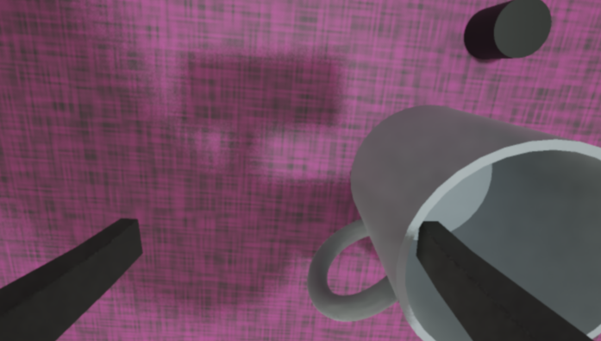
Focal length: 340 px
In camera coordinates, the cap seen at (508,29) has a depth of 151 millimeters.
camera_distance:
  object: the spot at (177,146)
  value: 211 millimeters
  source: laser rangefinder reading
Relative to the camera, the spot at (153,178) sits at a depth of 217 millimeters.
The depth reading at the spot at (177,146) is 211 millimeters.
